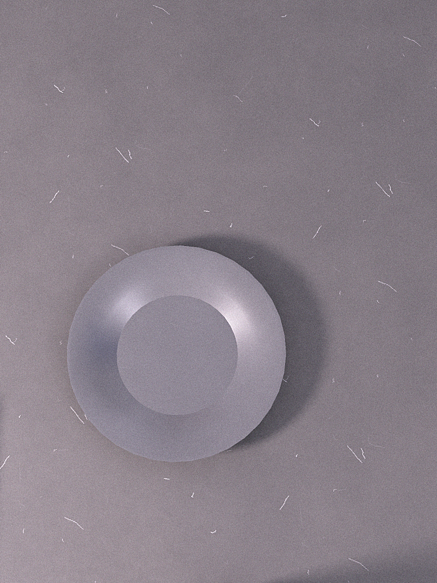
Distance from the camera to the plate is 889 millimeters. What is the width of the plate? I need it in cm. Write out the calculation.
Depth = 88.9 cm (from the question)
Edge pixels: (97, 428), (255, 278)
Size in the image = sqrt((255 - 97)^2 + (428 - 278)^2) = 218 px
Focal length ≈ 960 px
Actual size = depth * size in the image / focal length = 88.9 * 218 / 960 = 20.2 cm
